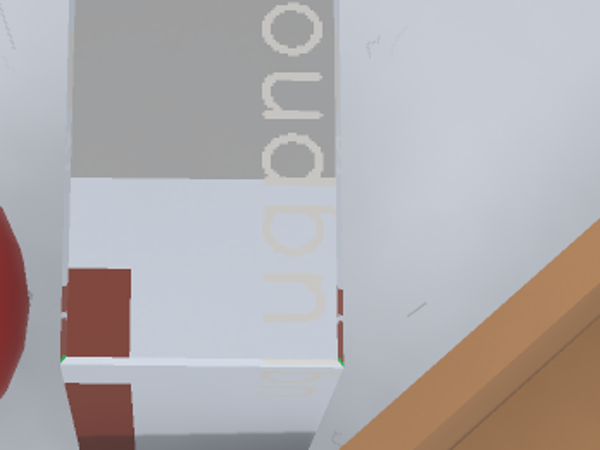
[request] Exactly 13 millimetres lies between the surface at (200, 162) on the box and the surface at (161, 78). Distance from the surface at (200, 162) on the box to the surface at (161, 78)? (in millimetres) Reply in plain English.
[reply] I get 13 millimetres.
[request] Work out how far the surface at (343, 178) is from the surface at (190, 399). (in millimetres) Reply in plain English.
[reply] 173 millimetres
